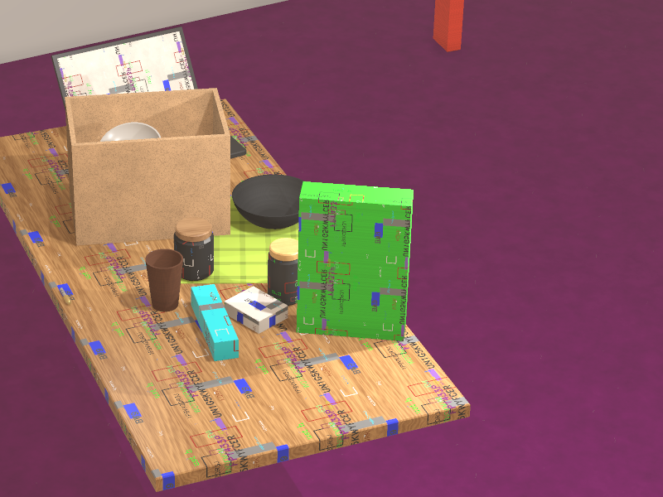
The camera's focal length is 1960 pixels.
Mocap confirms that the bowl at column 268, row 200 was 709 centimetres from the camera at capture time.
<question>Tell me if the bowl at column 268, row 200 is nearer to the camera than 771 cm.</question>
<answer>yes</answer>
